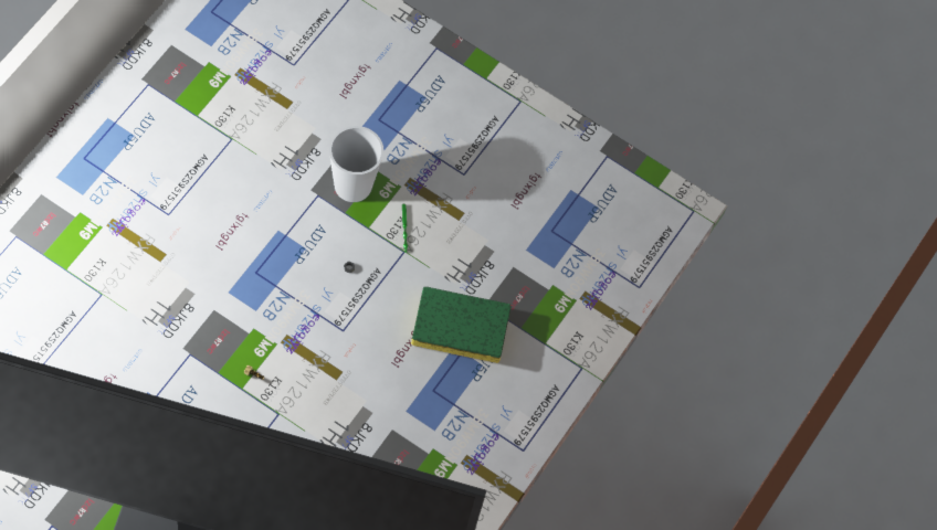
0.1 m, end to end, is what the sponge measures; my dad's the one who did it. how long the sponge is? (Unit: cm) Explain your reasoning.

Real size ≈ 10.0 cm (your figure)
There's nothing to calculate: the length is 10.0 cm.
